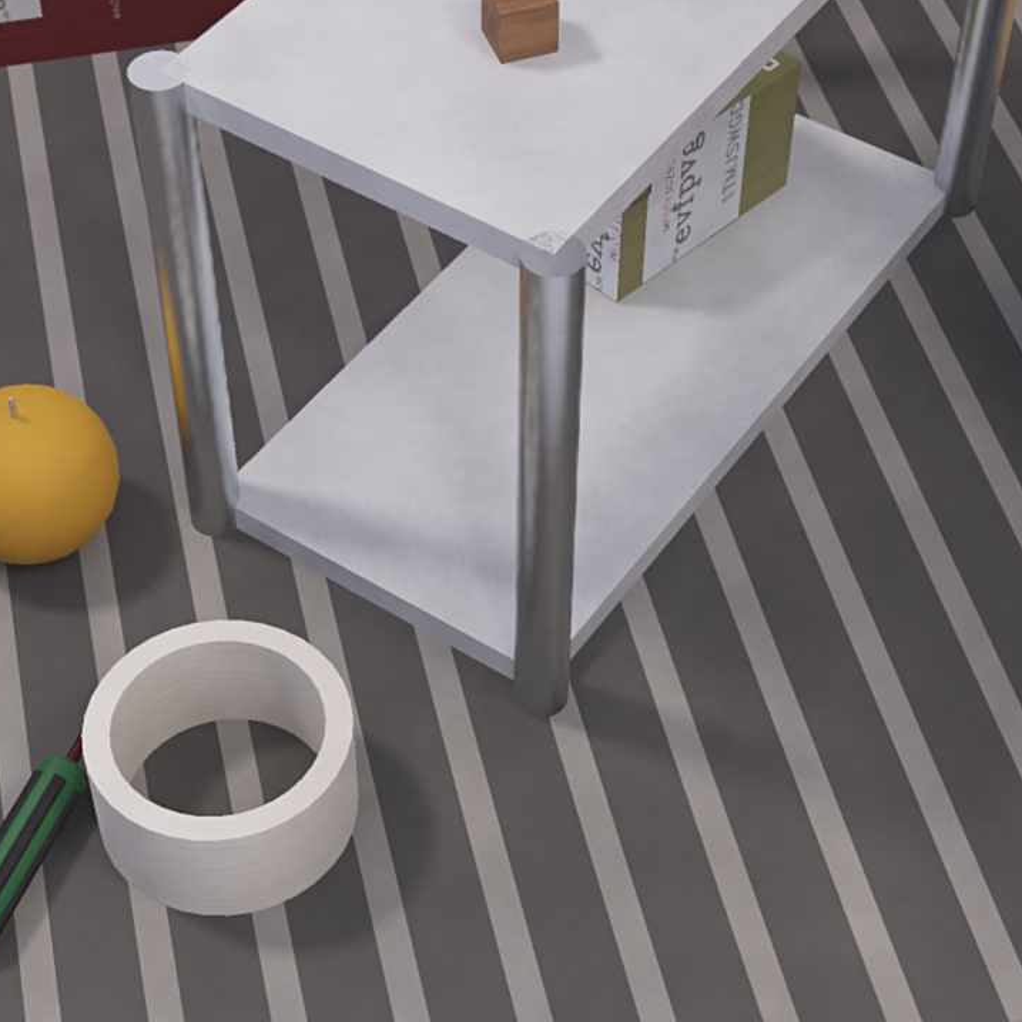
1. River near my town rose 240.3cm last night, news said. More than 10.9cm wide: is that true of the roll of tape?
no
